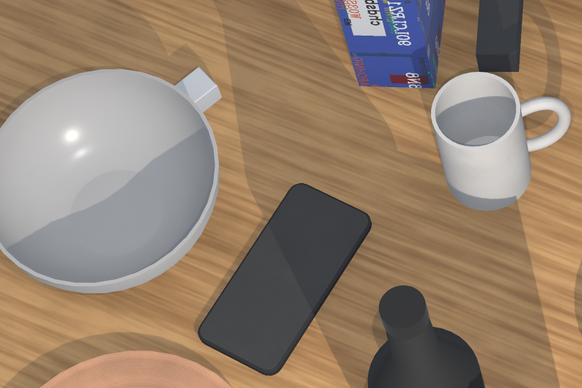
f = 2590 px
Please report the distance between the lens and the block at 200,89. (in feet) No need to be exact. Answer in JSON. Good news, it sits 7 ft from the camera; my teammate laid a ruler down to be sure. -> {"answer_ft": 7}
